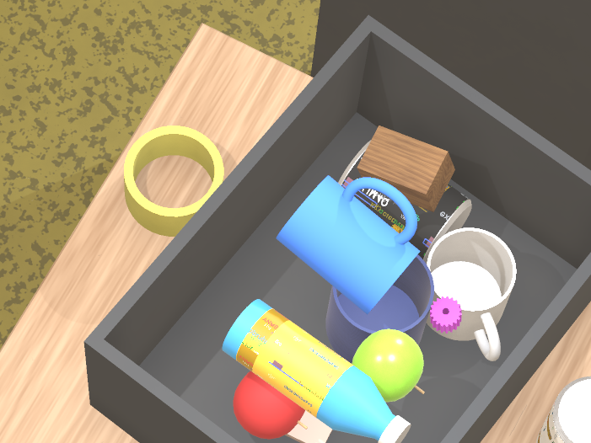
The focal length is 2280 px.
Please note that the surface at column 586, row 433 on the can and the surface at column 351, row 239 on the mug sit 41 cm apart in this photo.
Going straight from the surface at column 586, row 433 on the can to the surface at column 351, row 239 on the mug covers 41 cm.
